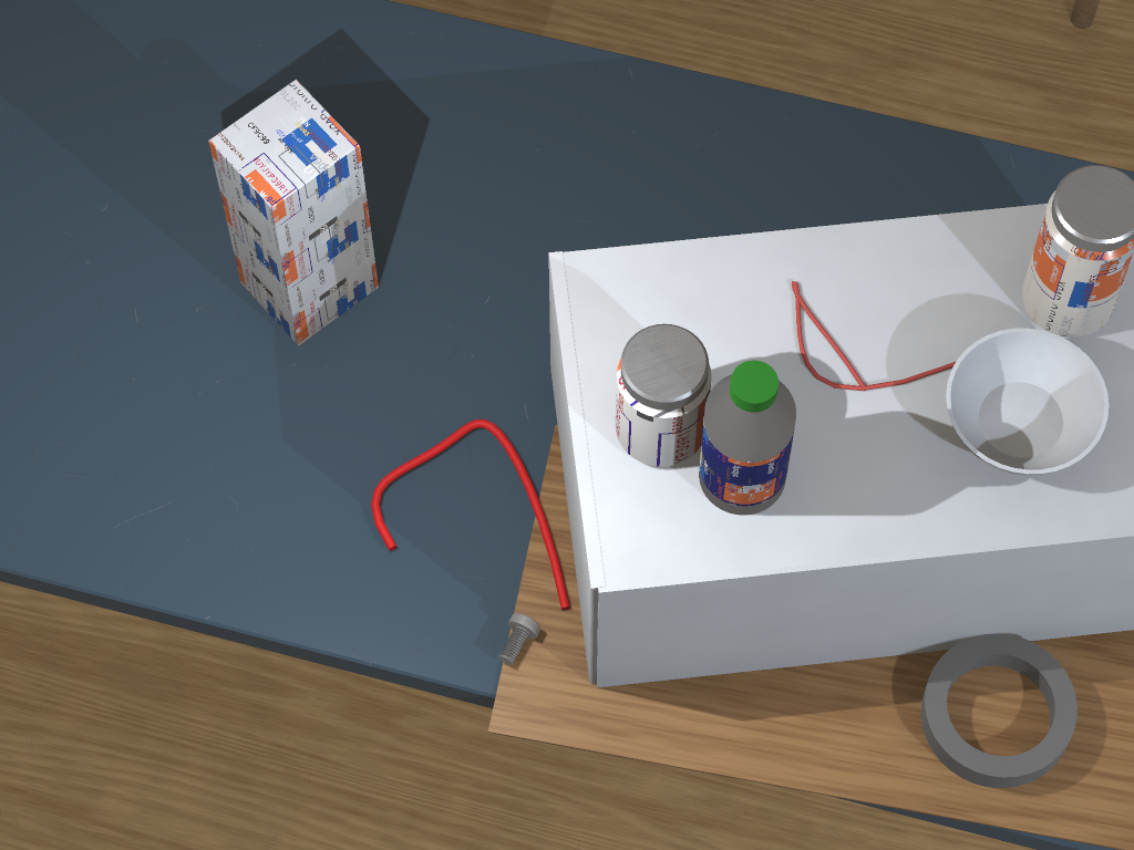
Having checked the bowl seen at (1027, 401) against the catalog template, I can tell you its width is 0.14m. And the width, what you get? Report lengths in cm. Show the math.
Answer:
Physical size = 14.0 cm (given)
So the width is 14.0 cm.
